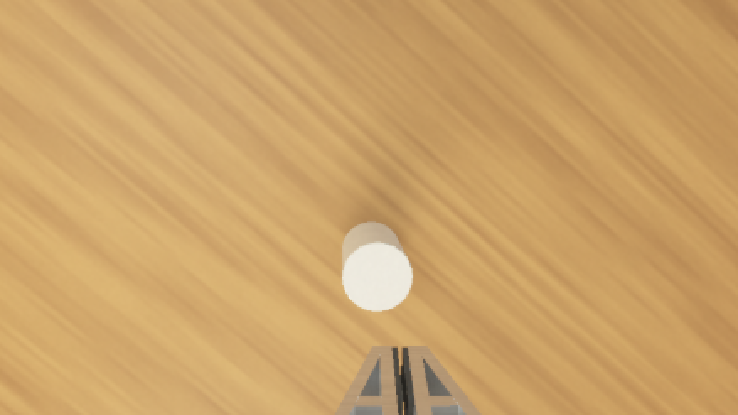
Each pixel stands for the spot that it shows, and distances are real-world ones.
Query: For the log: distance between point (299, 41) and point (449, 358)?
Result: about 13.5 cm
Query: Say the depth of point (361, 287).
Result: about 21.7 cm
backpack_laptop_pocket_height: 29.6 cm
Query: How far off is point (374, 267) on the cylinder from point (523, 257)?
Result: about 7.5 cm
